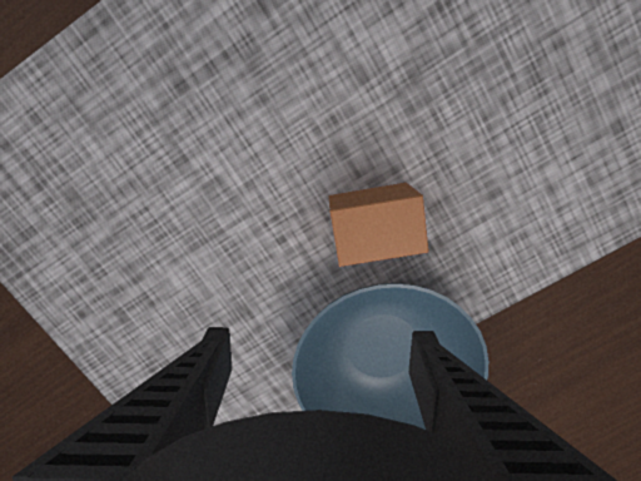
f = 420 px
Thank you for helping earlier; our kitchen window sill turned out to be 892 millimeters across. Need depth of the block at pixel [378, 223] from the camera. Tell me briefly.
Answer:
Looks like 320 millimeters.
